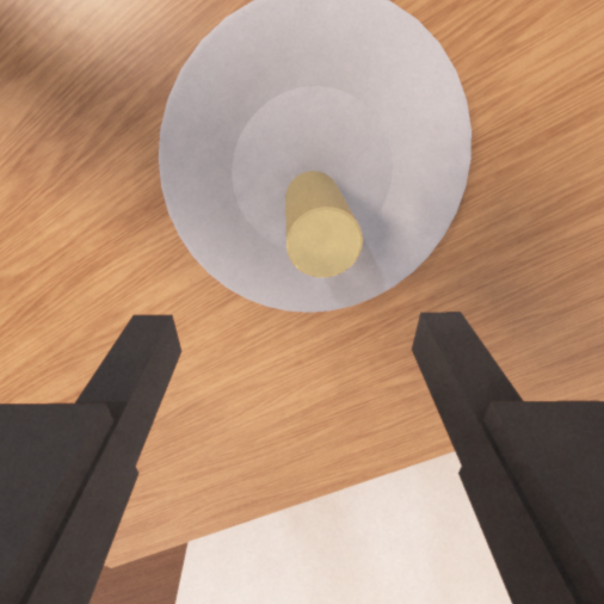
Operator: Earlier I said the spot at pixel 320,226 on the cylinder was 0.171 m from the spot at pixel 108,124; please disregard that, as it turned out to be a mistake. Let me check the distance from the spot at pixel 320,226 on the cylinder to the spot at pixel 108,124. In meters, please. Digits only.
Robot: 0.15
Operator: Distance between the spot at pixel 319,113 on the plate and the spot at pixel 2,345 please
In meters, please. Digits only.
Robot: 0.316
